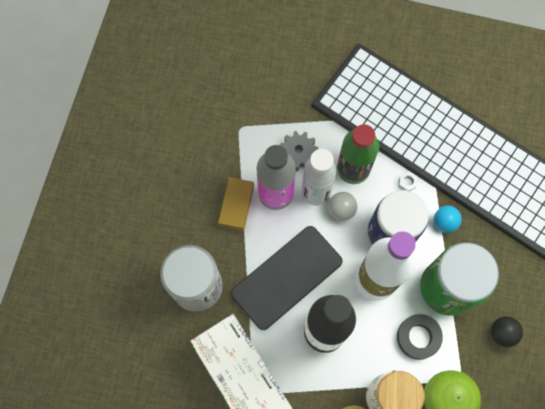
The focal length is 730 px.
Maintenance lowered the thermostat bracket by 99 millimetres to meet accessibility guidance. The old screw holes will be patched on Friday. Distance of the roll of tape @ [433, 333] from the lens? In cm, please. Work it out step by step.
Real size ≈ 6.2 cm
Edges: (403, 321), (436, 353)
Size in pixels = √((436 - 403)² + (353 - 321)²) = 46 px
Distance from the camera = focal length · real size / size in pixels = 730 · 6.2 / 46 = 98.4 cm
